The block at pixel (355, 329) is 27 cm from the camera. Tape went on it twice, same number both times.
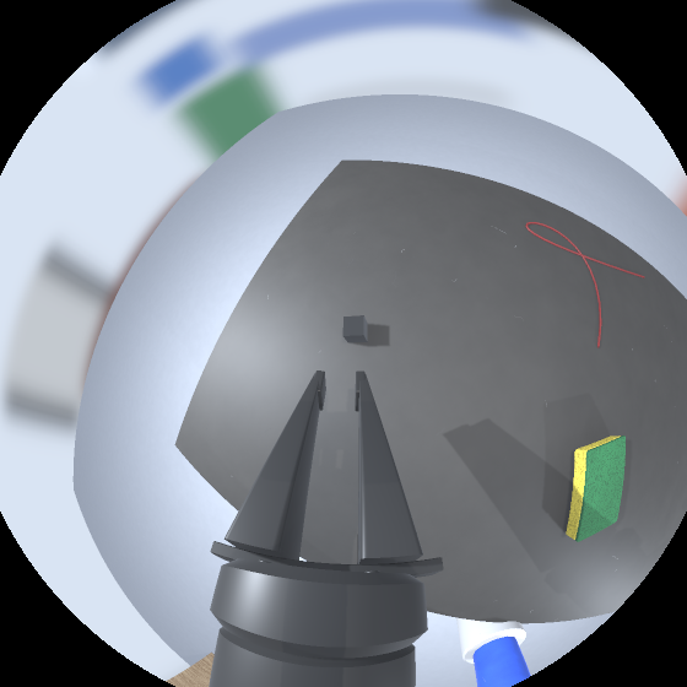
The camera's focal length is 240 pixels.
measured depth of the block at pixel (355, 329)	27 cm.
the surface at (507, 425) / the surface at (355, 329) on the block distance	20.9 cm.
